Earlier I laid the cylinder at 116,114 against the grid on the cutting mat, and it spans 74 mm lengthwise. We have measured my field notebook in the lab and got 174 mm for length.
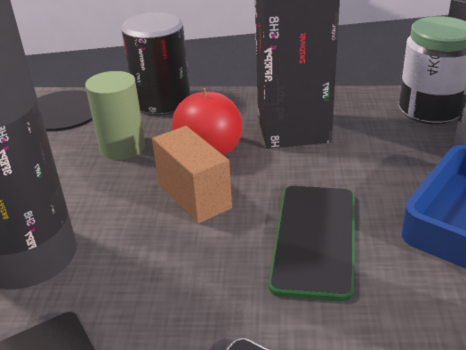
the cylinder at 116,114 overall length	74 mm
